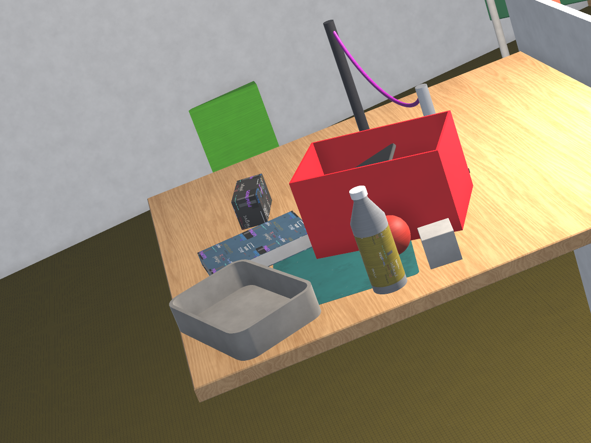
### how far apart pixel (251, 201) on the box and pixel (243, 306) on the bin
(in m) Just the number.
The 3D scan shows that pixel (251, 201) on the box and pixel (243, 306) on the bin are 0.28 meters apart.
0.28

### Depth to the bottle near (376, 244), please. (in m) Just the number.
1.5

